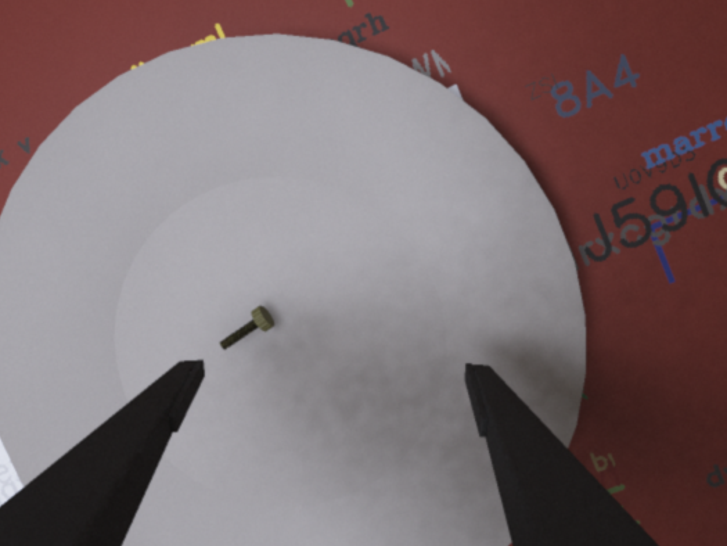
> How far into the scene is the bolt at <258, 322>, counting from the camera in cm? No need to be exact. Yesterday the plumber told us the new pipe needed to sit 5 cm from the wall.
22 cm
